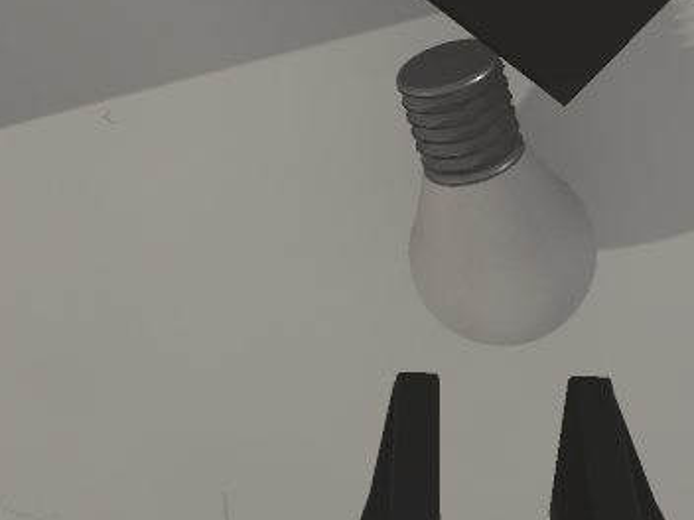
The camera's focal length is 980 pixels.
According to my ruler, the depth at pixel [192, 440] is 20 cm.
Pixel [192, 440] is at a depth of 20 cm.
